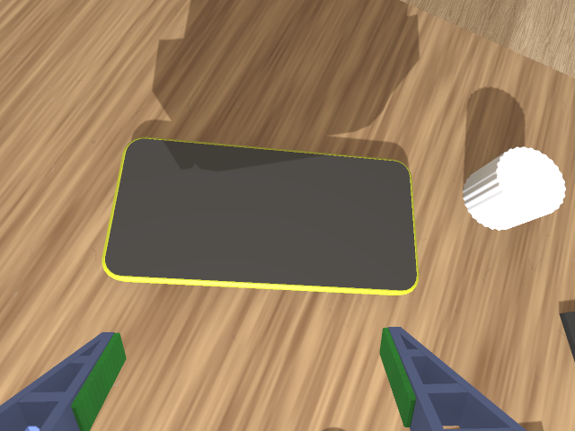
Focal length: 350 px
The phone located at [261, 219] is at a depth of 0.179 meters.
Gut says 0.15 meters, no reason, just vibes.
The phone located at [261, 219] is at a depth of 0.179 meters.
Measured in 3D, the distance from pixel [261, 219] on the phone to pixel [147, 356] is 0.082 meters.
